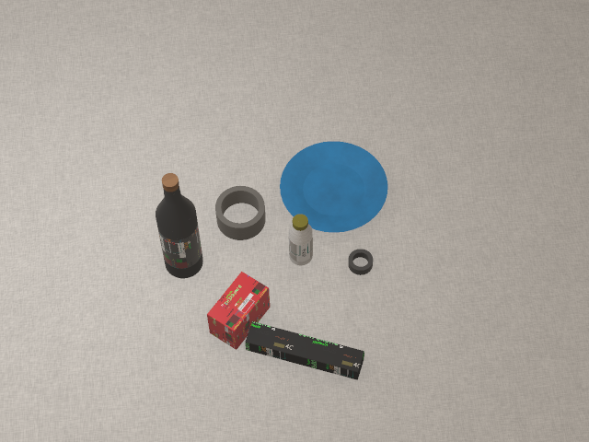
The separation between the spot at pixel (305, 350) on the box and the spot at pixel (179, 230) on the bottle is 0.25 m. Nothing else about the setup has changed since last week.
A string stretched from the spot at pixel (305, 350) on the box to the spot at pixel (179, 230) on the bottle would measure 0.25 m.
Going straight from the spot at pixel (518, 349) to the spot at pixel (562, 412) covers 0.11 m.
